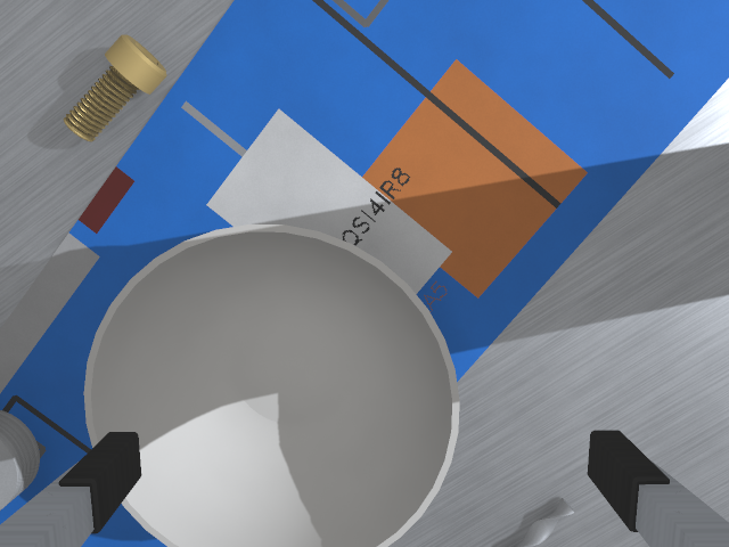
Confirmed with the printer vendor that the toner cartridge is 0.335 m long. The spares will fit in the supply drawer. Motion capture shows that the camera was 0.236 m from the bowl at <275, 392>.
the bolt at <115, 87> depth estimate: 0.205 m
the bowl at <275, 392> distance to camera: 0.236 m
